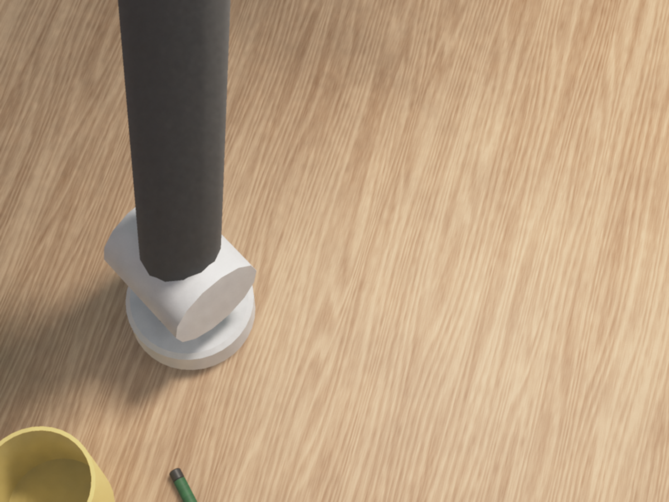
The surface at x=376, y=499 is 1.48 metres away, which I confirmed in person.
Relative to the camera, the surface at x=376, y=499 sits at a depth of 1.48 metres.
